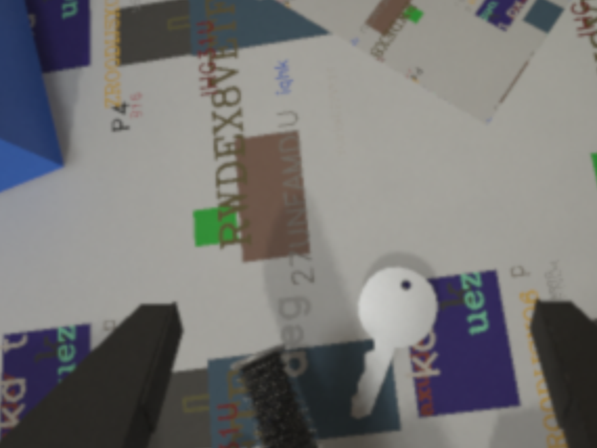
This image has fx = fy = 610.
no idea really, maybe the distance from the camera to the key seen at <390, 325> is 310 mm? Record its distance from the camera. 220 mm
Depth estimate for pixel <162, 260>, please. 245 mm
